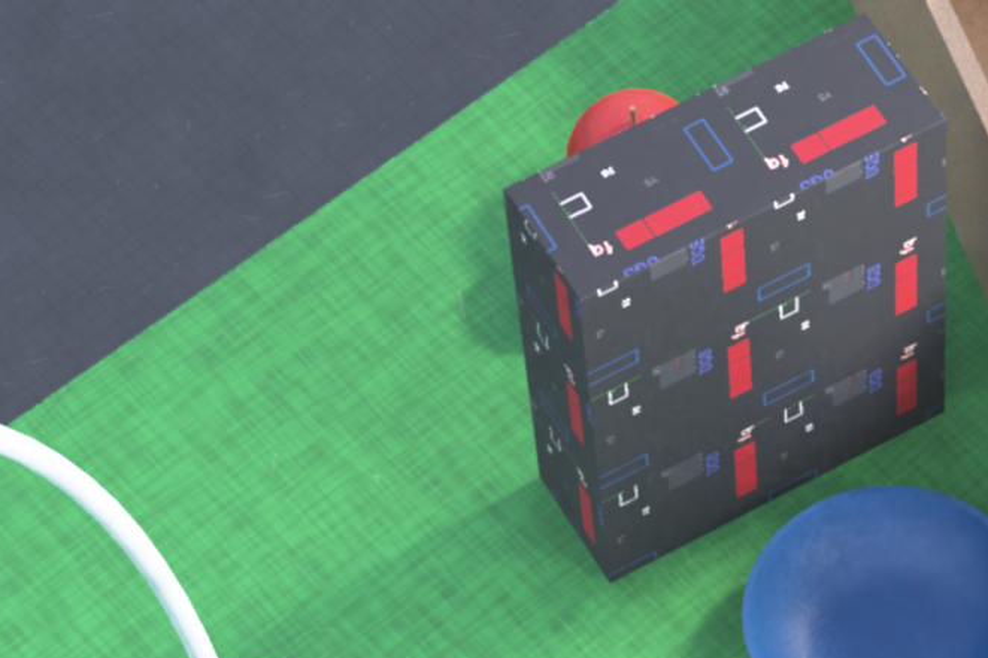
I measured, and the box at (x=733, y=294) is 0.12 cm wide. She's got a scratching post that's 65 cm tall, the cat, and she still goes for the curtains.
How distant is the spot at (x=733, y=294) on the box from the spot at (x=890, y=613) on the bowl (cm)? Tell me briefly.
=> 18 cm
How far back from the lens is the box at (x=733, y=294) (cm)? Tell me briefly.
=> 193 cm from the camera.
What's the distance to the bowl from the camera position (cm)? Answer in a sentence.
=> The camera is 205 cm from the bowl.
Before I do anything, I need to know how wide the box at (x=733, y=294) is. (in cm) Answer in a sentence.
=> That 0.12 cm doesn't fit this picture. I'd estimate 19 cm.
